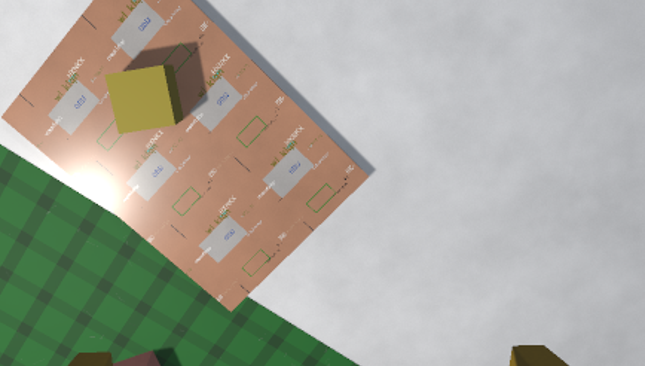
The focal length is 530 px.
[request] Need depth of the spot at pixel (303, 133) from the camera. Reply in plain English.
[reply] The camera is 36.9 cm from the spot at pixel (303, 133).
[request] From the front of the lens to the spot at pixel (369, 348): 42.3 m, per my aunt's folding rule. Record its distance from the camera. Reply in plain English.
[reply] That 42.3 m doesn't fit this picture. I'd estimate 42.3 cm.
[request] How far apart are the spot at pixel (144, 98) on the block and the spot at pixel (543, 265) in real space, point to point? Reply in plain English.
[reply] Estimated: 31.5 cm.
